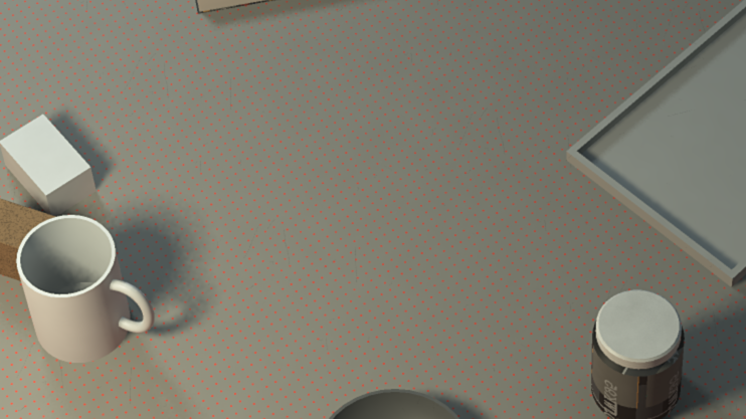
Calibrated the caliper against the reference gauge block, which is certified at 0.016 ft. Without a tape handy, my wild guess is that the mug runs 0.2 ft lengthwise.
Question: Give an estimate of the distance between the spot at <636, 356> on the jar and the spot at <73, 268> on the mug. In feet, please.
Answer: 1.7 ft.

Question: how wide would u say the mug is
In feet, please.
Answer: 0.3 ft.

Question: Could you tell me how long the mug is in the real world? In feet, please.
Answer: 0.4 ft.

